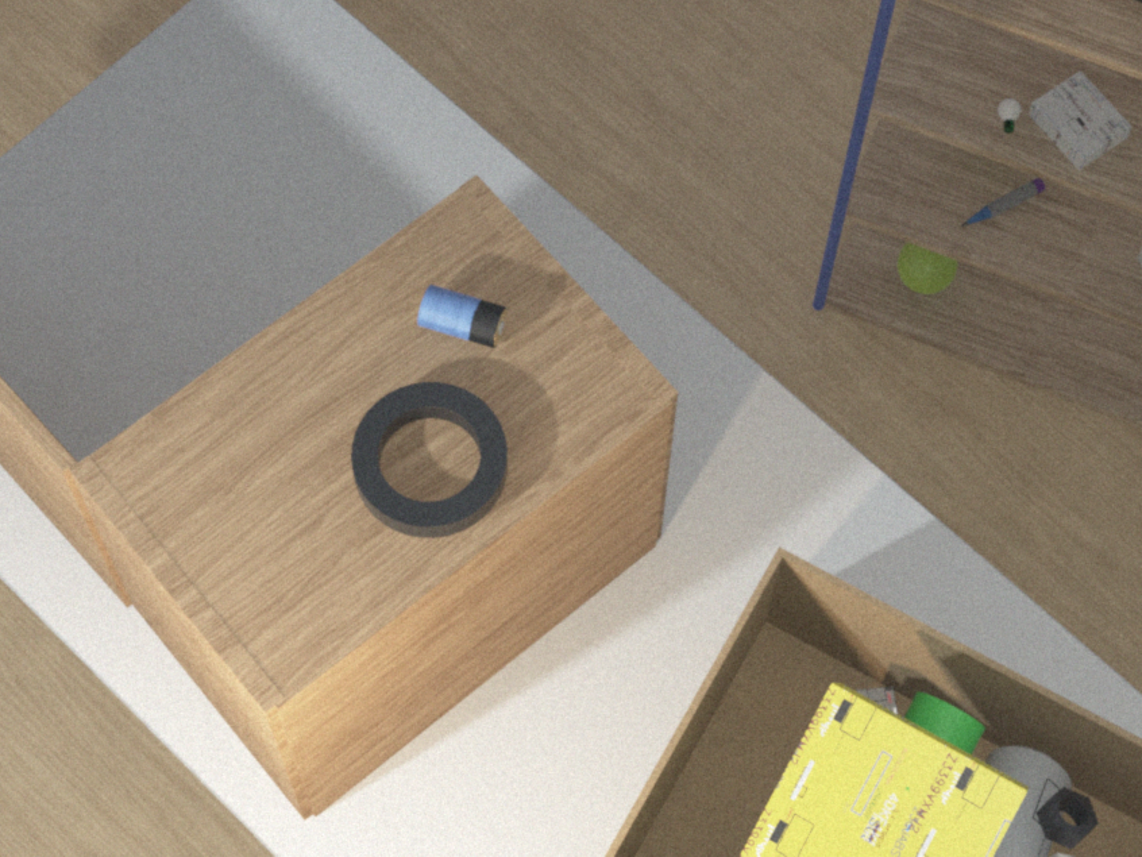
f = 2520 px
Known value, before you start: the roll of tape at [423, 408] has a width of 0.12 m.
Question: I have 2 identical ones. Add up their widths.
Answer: 0.24 m

